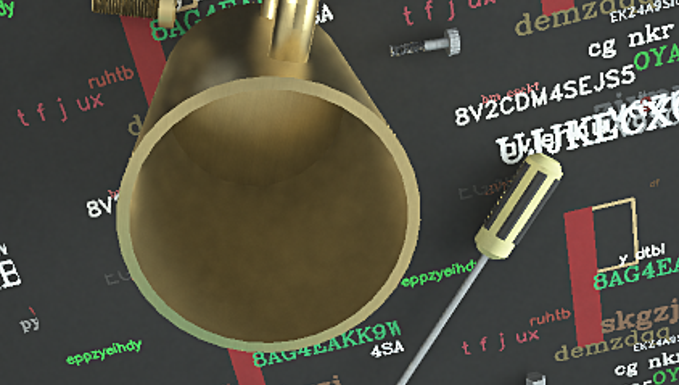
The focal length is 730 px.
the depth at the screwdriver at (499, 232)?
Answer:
Roughly 298 millimetres.
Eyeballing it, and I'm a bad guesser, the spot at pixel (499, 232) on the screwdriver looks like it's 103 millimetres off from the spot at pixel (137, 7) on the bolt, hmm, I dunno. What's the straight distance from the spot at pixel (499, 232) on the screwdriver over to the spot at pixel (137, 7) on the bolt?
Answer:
Roughly 164 millimetres.
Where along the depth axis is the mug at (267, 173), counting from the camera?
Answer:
Roughly 285 millimetres.
